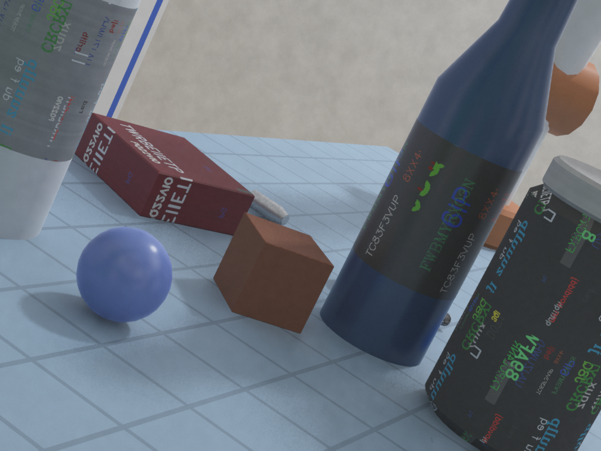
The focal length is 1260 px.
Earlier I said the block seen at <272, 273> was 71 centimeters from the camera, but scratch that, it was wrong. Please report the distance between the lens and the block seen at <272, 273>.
60.6 centimeters.
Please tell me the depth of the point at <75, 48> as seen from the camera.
53.7 centimeters.
